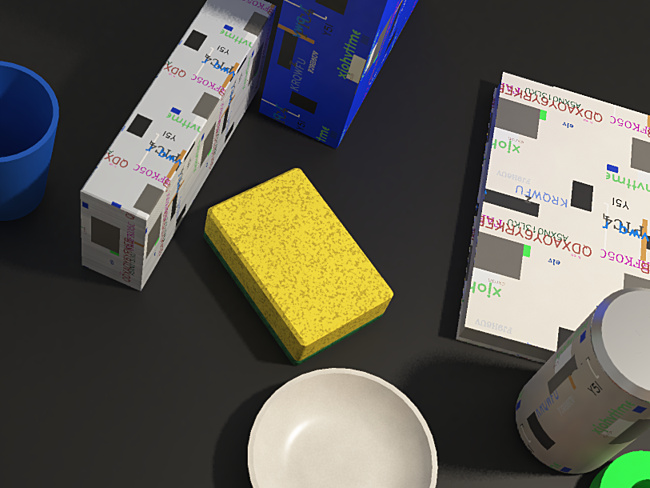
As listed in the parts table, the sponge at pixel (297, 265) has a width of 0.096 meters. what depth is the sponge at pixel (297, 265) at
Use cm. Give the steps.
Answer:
Physical size ≈ 9.6 cm (from the question)
Edges: (246, 297), (344, 228)
Apparent size = √((344 − 246)² + (297 − 228)²) = 120 px
Focal length ≈ 1040 px
Distance = focal length × physical size ÷ apparent size = 1040 × 9.6 ÷ 120 = 83.2 cm
